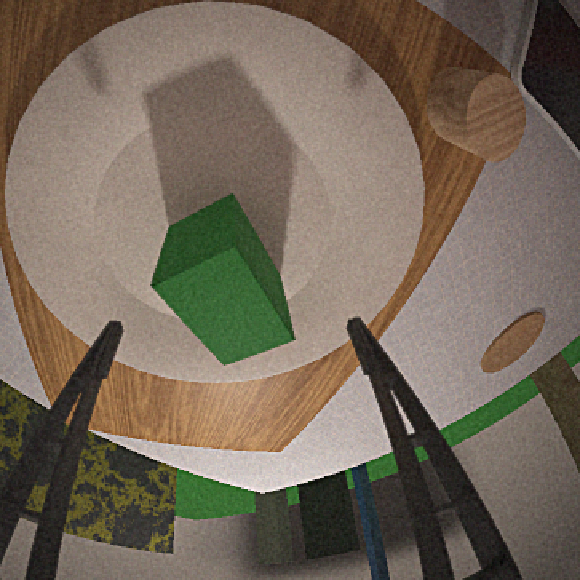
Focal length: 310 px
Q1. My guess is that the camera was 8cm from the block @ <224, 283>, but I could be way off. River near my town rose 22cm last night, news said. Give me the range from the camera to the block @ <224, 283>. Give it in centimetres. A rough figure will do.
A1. 11cm.

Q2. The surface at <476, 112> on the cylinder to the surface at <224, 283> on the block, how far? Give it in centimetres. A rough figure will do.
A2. 12cm.

